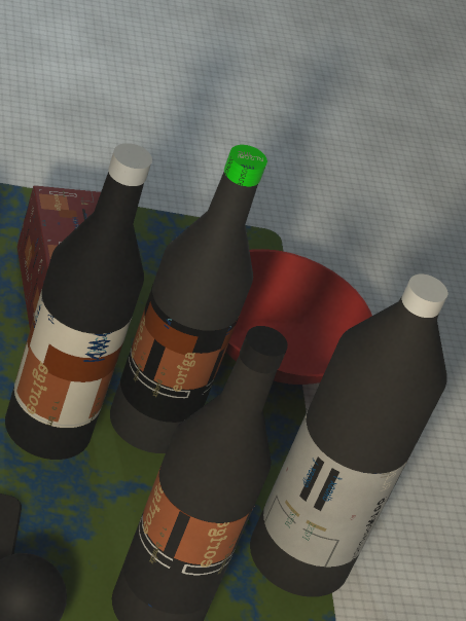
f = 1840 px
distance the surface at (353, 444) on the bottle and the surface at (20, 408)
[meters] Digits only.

0.3

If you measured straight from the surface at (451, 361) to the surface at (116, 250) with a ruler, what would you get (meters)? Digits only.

0.49

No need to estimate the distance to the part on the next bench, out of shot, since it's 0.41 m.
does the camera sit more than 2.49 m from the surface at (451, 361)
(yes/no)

No

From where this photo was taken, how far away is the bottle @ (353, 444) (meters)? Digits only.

1.41

